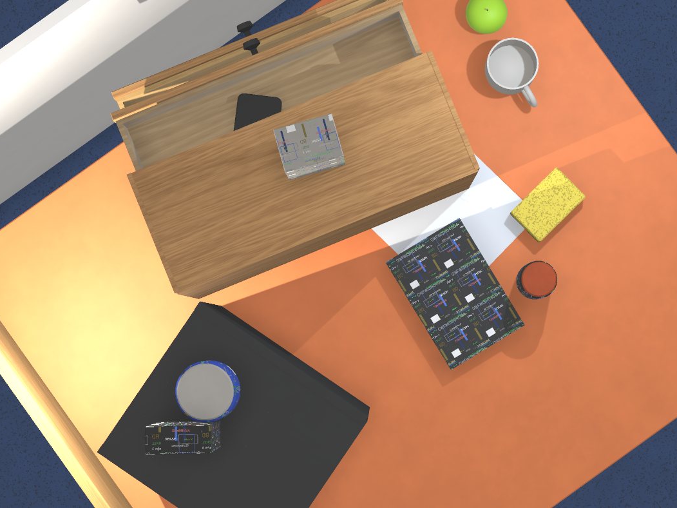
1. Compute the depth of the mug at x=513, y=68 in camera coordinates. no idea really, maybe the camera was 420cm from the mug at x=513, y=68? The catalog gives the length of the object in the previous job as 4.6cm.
That's 383cm.
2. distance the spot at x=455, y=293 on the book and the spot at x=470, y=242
Estimated: 9cm.
